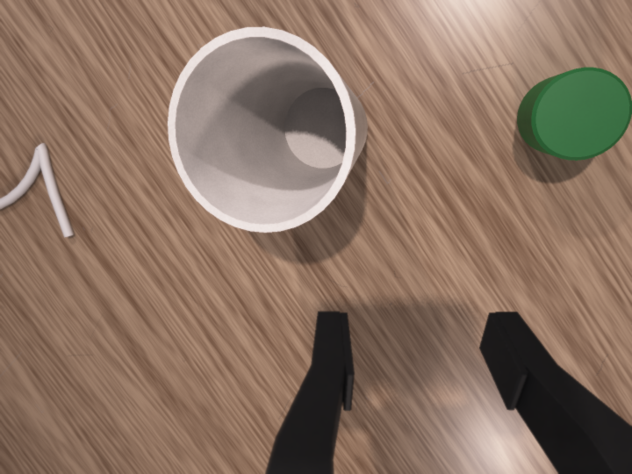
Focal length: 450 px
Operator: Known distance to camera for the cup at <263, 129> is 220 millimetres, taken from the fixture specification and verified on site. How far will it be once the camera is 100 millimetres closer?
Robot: 120 millimetres
